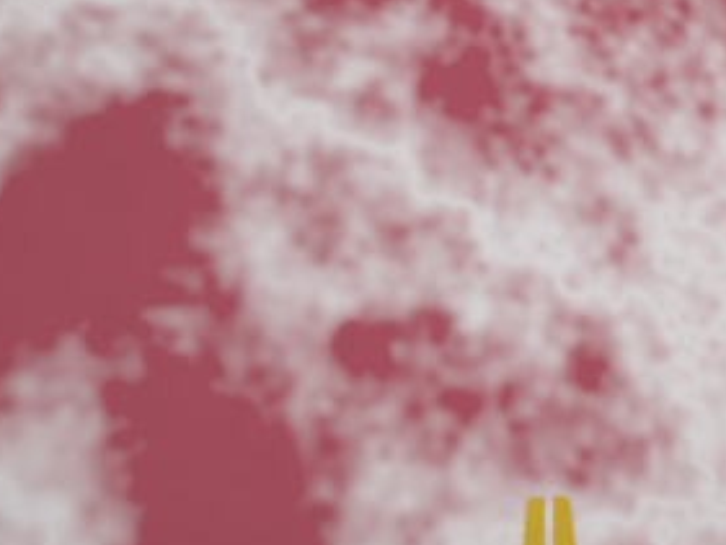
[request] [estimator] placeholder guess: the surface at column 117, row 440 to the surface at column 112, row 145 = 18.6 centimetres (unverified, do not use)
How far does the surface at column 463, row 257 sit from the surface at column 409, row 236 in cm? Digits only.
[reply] 1.1
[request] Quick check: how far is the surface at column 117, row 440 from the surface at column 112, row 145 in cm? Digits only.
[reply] 5.1
